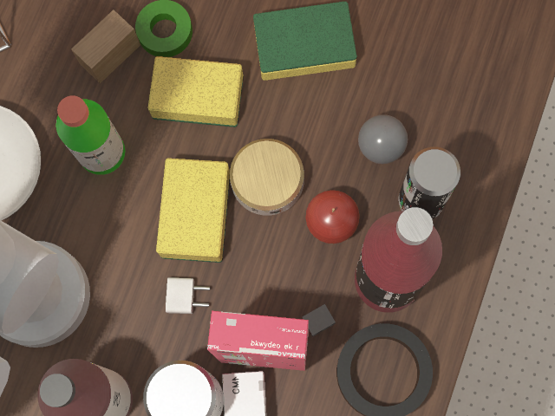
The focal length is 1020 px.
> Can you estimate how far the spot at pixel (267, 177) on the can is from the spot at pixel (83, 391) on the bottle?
33.4 centimetres
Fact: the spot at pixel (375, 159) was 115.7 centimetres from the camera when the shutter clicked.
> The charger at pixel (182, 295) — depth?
114.9 centimetres
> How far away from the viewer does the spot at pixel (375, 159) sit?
115.7 centimetres
